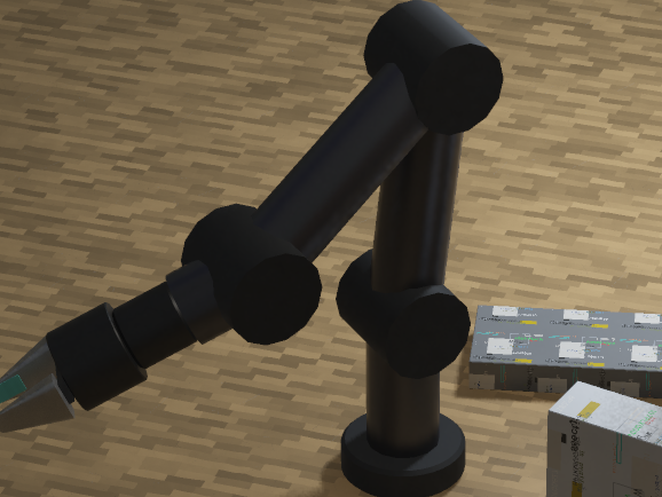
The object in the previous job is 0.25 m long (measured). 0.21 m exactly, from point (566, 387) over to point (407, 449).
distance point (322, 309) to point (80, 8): 0.68 m
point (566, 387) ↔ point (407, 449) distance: 0.21 m
